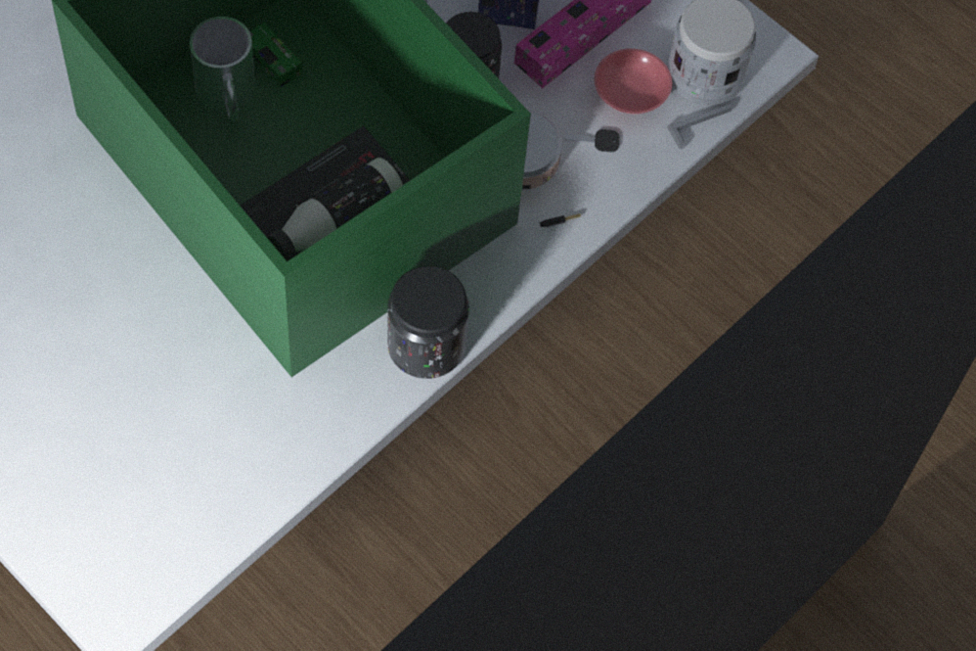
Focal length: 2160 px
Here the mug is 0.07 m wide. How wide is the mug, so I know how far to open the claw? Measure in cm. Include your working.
Physical span = 7.0 cm (as stated)
So the width is 7.0 cm.
